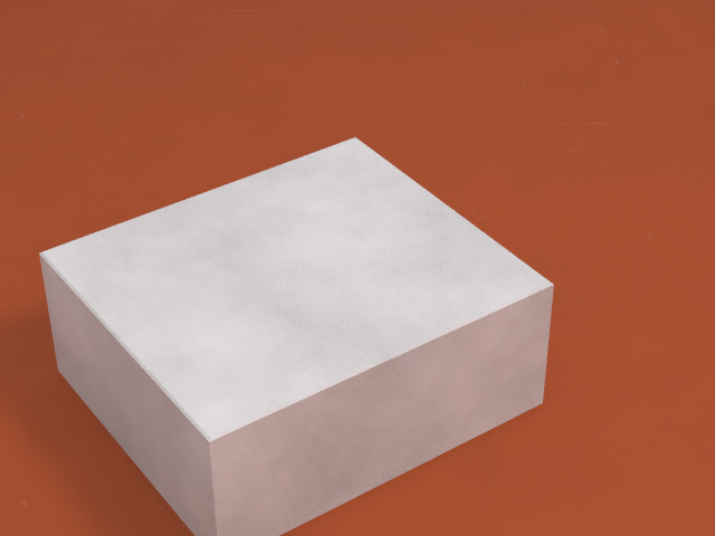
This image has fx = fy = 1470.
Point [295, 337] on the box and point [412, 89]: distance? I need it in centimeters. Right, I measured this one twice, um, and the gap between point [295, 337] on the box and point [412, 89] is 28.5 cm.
28.5
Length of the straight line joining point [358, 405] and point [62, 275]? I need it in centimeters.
12.1
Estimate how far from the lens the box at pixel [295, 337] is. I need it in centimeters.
50.2
